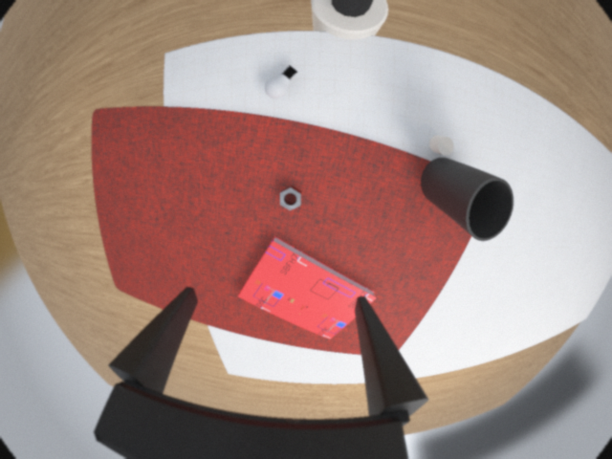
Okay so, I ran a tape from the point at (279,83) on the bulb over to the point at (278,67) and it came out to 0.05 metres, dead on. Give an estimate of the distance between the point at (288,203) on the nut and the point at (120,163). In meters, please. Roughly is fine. 0.4
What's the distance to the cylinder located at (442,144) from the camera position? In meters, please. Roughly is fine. 0.31
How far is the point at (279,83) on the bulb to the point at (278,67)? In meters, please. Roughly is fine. 0.05
